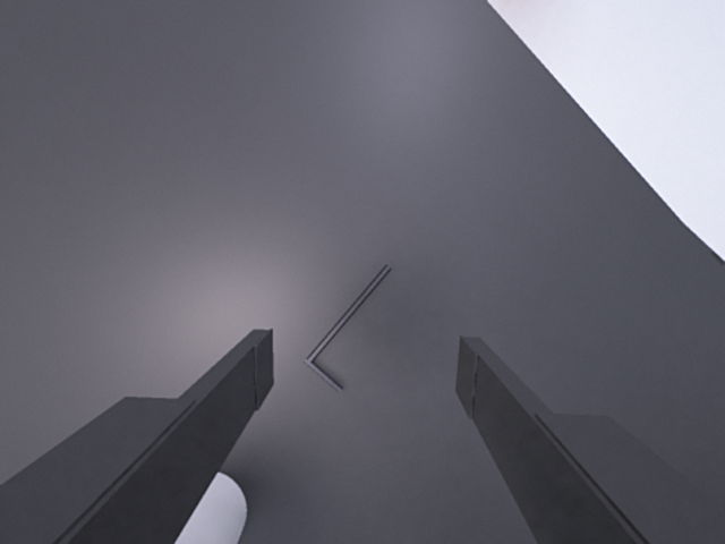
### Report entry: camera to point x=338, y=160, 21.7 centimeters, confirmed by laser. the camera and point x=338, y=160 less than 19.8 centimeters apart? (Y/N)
N

